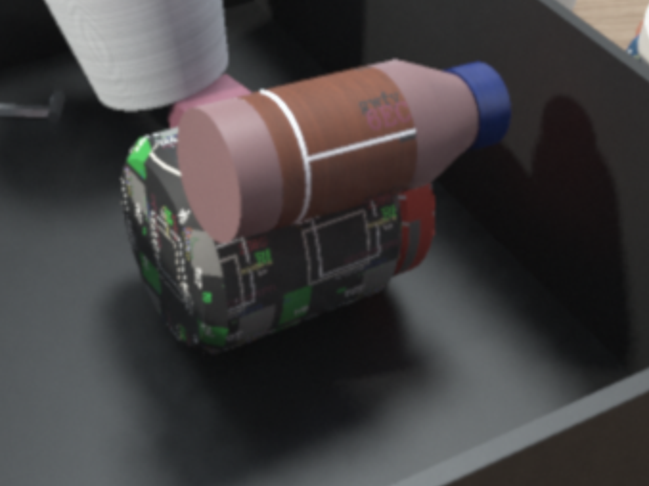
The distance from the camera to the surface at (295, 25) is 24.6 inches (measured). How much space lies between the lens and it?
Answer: The stated value is 24.6 inches.
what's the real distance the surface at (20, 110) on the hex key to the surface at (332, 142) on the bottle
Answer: Straight line: 9.4 inches.
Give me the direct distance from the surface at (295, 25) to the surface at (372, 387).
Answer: 9.3 inches
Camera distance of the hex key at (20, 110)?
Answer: The depth is 22.3 inches.
